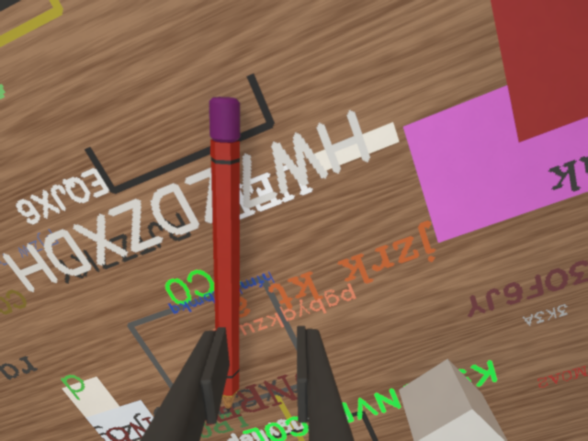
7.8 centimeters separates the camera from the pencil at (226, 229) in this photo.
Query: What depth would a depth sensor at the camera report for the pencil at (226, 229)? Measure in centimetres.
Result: I'll go with the given 7.8 centimetres.
